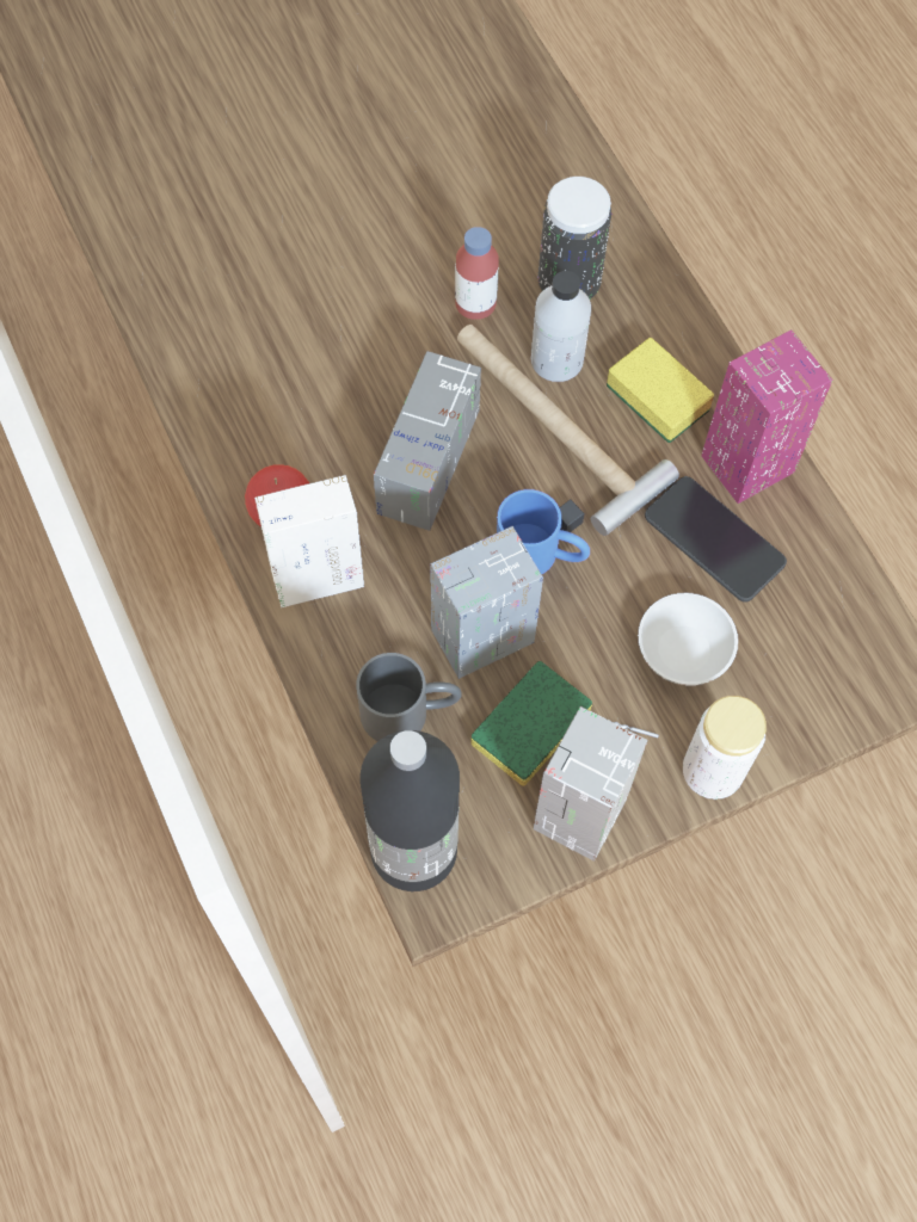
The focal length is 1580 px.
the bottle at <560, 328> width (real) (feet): 0.2
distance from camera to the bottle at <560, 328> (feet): 5.7
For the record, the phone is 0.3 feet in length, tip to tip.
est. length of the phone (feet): 0.3
